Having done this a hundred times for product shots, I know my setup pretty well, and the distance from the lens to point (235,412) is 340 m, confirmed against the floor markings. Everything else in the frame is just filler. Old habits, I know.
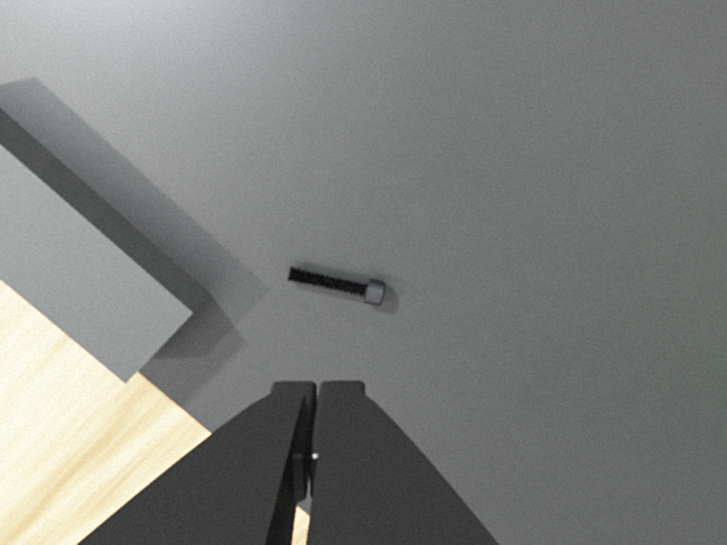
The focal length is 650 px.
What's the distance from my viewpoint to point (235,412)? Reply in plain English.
About 338 mm, going by the photo. Is 340 m a typo?

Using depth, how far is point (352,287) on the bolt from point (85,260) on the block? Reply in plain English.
~120 mm

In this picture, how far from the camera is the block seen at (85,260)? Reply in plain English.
Approximately 286 mm.

